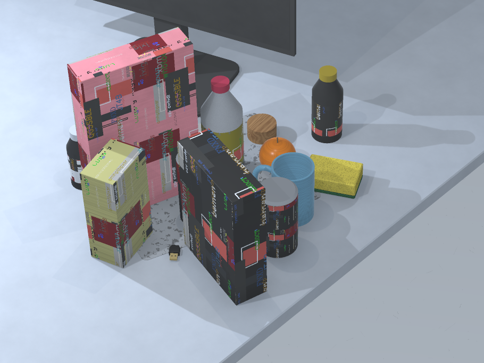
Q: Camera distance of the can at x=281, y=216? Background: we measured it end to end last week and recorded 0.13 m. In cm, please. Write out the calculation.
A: Actual size: about 13.0 cm, as given
Opposite edges: (278, 177), (285, 256)
Size in the image = sqrt((285 - 278)^2 + (256 - 177)^2) = 79 px
Focal length: about 1390 px
Depth = focal length * actual size / size in the image = 1390 * 13.0 / 79 = 228.7 cm
